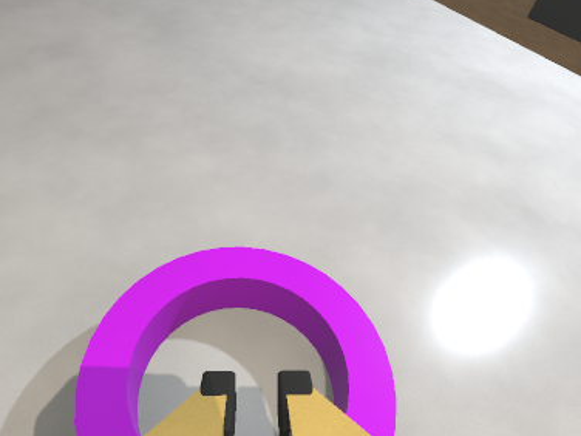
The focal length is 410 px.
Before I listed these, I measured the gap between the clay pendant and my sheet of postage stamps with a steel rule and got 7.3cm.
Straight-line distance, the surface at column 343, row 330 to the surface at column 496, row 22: 246cm.
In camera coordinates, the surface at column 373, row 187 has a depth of 25cm.
